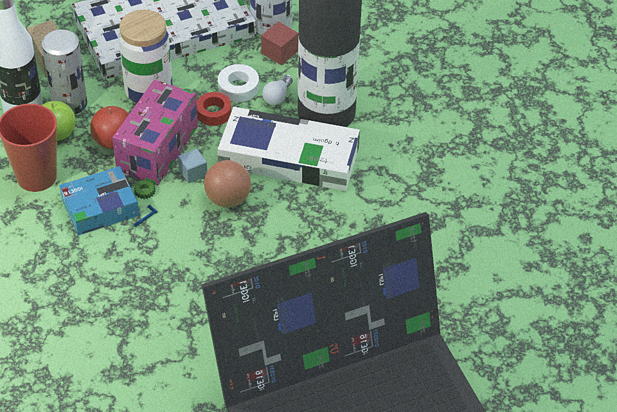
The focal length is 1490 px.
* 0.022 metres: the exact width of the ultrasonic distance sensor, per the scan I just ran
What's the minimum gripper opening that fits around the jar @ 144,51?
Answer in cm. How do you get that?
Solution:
Distance from the camera ≈ 218.4 cm
Edge pixels: (121, 58), (170, 52)
Size in pixels = sqrt((170 - 121)^2 + (58 - 52)^2) = 49 px
Real size = distance from the camera * size in pixels / focal length = 218.4 * 49 / 1490 = 7.2 cm
